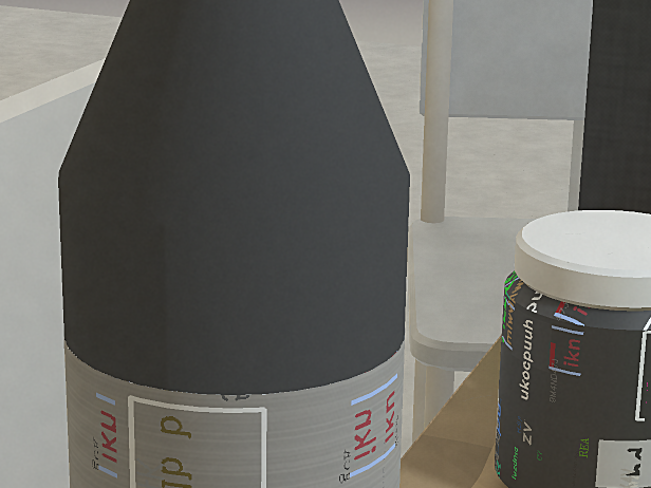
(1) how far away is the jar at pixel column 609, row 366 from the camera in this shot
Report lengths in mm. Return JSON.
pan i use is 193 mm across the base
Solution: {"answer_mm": 590}
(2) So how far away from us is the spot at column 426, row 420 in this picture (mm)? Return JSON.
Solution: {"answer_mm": 1685}
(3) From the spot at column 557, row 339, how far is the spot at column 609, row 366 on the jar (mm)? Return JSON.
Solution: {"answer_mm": 20}
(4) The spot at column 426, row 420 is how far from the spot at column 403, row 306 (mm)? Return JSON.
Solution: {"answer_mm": 1324}
